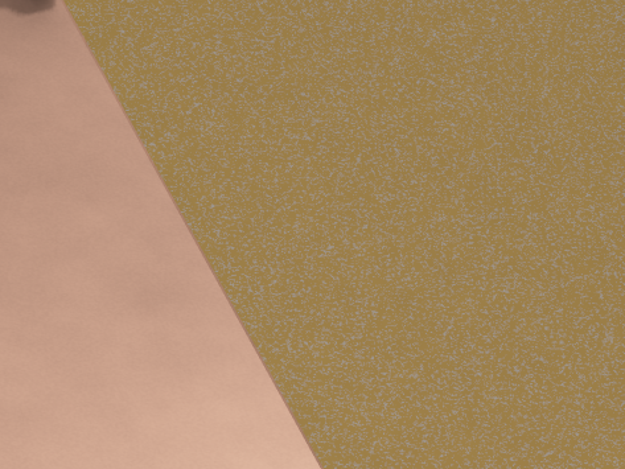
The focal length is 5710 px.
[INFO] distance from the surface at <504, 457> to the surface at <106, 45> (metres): 0.4
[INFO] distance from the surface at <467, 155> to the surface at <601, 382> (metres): 0.2
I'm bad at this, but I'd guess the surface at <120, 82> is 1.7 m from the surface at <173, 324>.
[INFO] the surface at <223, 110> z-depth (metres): 2.9
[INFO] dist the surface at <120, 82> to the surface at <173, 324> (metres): 1.6
